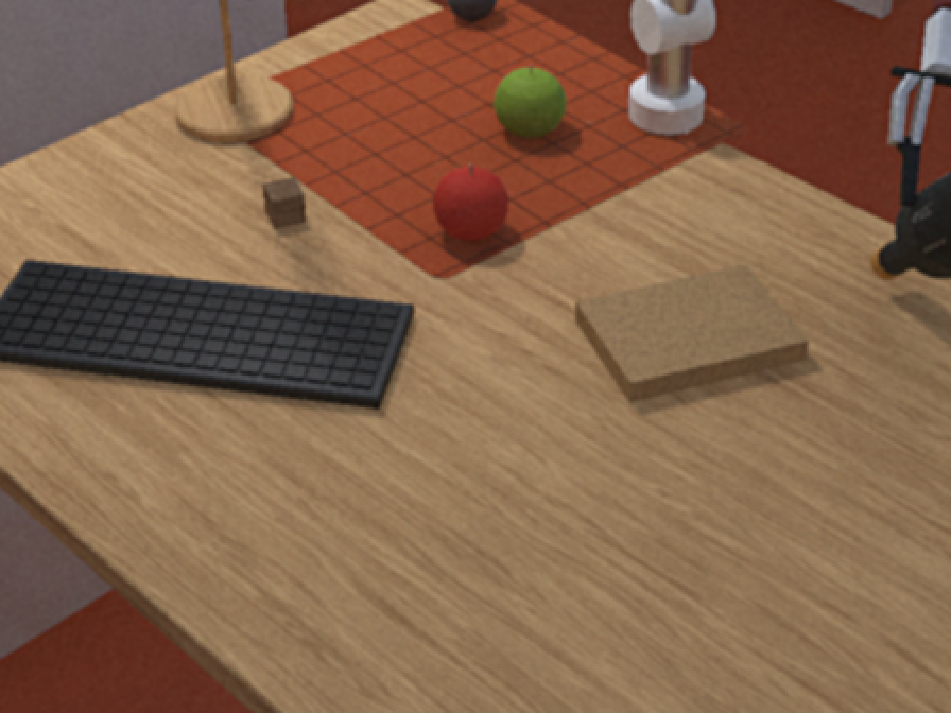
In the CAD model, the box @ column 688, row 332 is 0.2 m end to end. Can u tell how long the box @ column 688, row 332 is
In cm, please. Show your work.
True size = 20.0 cm (your figure)
Answer: 20.0 cm
